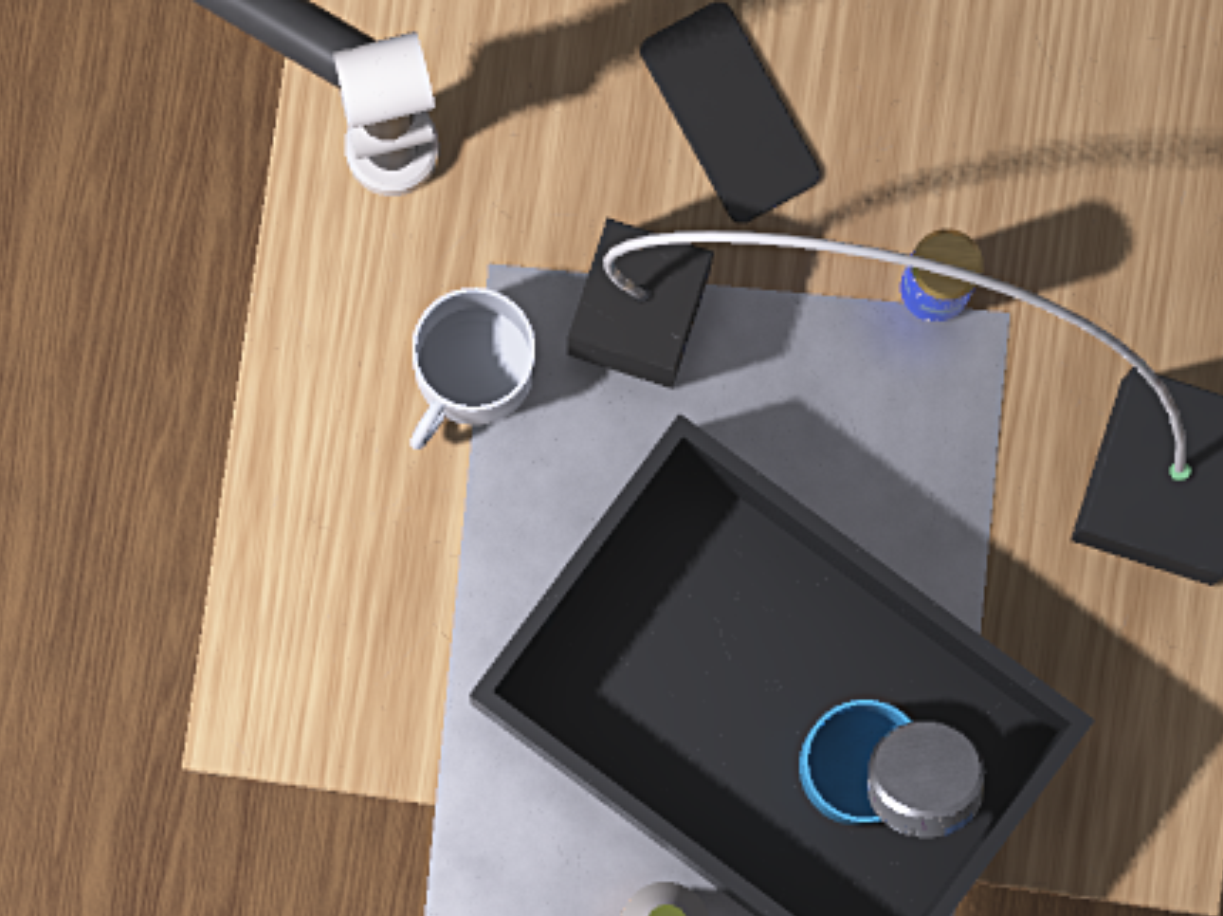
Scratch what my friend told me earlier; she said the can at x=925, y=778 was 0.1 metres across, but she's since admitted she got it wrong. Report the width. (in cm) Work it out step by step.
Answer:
Depth ≈ 415.2 cm
Edges: (868, 779), (982, 779)
Apparent size = 982 - 868 = 114 px
Focal length ≈ 5680 px
Physical size = depth * apparent size / focal length = 415.2 * 114 / 5680 = 8.3 cm
